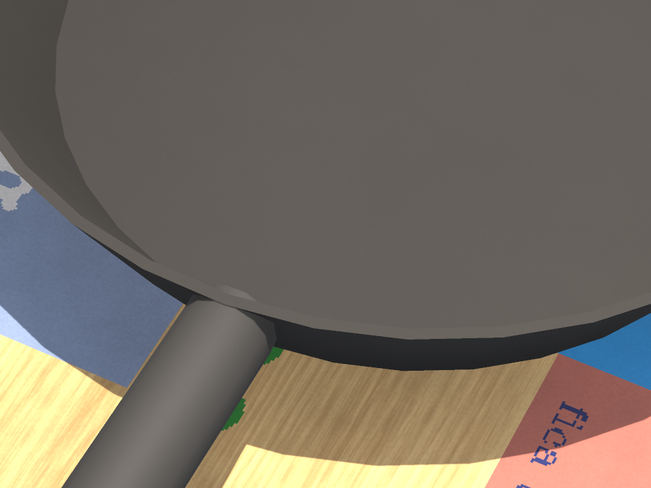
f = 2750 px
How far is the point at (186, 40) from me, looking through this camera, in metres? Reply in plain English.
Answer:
That's 0.715 meters.
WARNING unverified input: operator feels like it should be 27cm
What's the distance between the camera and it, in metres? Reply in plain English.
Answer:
0.715 meters or so.
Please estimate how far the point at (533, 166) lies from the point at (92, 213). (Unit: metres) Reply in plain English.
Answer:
My estimate is 0.114 meters.
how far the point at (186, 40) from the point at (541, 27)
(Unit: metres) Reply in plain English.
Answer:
It's about 0.093 meters.
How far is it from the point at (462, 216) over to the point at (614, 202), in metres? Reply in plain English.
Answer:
roughly 0.038 meters
